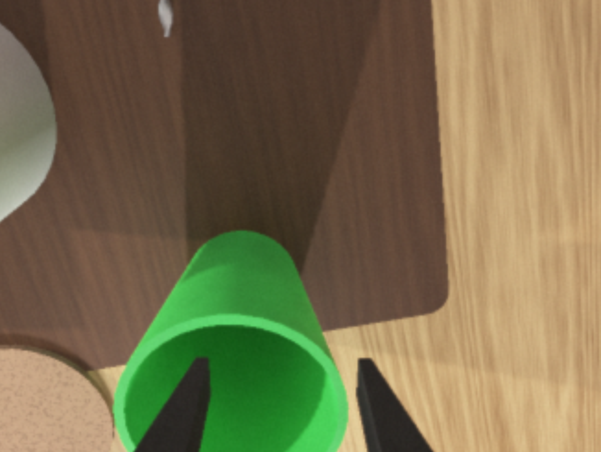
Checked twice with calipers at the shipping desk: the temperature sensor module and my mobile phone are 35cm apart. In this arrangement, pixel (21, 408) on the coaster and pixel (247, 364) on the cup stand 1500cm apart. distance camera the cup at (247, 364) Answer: roughly 23.5cm
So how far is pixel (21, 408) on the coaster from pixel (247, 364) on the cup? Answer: I think there's been a mix-up: it looks like 12.2cm, not 1500cm.
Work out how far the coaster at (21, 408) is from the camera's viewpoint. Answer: roughly 26.6cm
